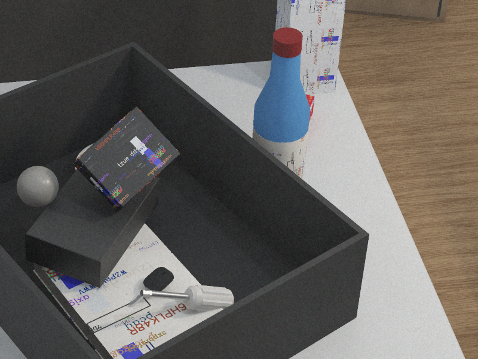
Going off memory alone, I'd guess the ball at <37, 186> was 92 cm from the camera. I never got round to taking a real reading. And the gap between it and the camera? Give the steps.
Real size ≈ 4.2 cm
Endpoints: (17, 186), (58, 186)
Size in the image = 58 − 17 = 41 px
Focal length ≈ 1160 px
Distance from the camera = focal length × real size / size in the image = 1160 × 4.2 / 41 = 118.8 cm
